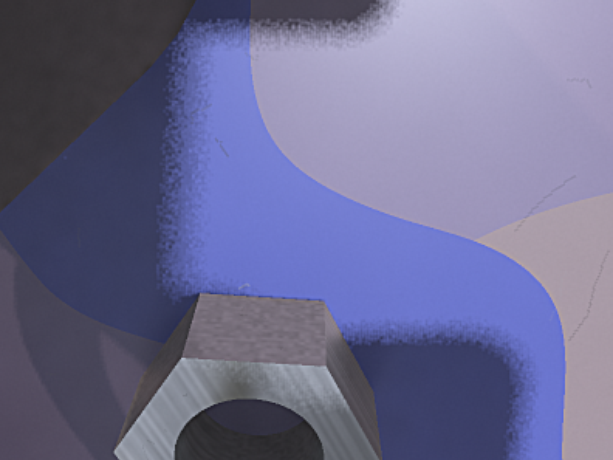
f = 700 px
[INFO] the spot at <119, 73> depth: 7 cm.
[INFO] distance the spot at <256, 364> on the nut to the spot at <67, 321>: 4.2 cm.
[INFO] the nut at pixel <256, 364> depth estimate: 10.8 cm.
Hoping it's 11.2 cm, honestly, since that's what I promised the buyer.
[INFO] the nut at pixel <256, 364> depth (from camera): 10.8 cm.
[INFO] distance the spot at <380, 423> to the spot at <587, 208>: 5.7 cm.
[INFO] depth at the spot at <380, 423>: 13.9 cm.
